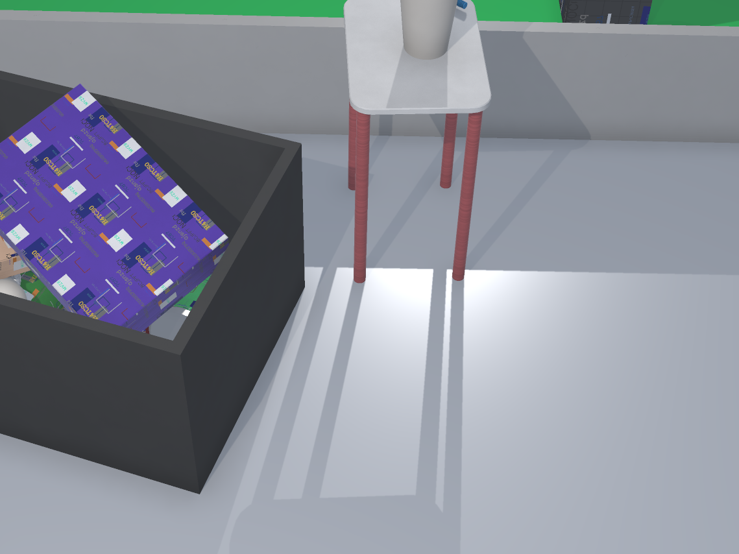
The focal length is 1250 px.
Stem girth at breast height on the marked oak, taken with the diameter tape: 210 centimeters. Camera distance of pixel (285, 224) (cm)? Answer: about 131.5 centimeters
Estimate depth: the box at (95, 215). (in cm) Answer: about 120.3 centimeters
